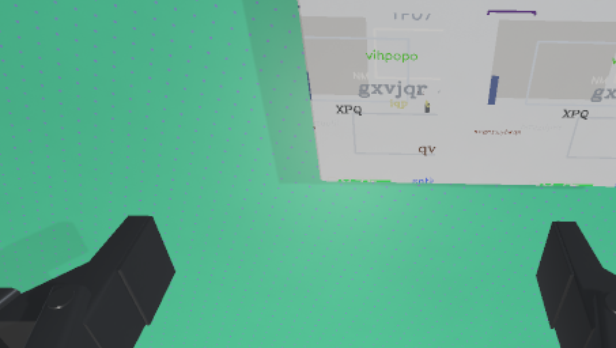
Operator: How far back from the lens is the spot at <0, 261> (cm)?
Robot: 36.7 centimeters
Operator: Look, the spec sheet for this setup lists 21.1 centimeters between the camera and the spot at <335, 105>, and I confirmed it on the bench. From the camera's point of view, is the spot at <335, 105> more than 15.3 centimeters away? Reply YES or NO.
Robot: YES
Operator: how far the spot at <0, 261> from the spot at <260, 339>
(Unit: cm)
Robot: 18.3 centimeters
